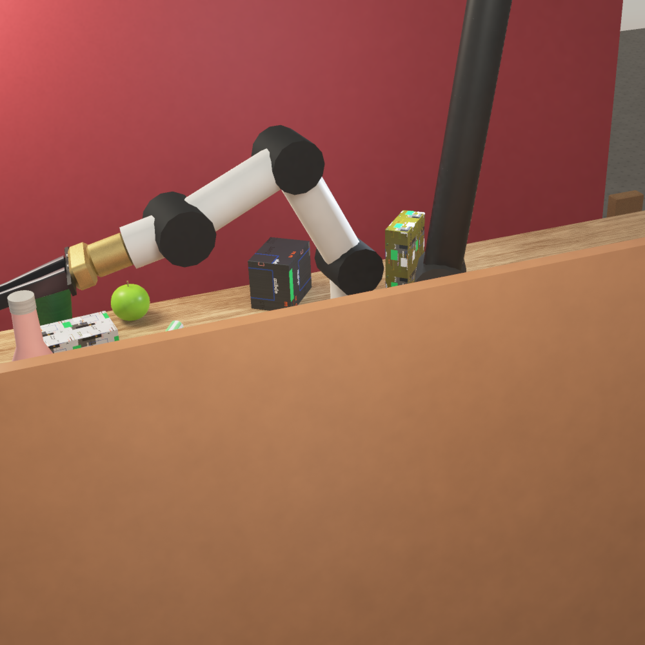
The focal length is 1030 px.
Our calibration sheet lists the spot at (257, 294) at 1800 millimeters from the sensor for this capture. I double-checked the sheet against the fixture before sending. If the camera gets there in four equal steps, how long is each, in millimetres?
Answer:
450 millimeters.
